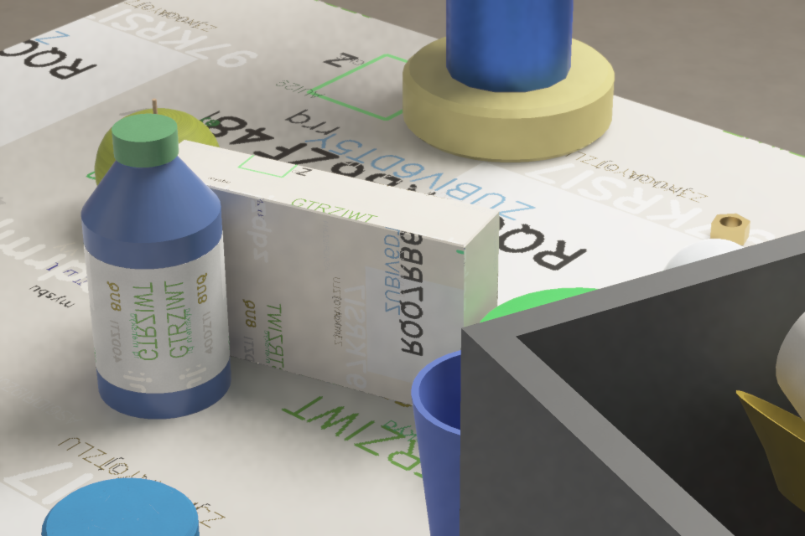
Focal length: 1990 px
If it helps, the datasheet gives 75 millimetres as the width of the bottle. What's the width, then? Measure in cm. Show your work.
Physical size ≈ 7.5 cm (your figure)
So the width is 7.5 cm.
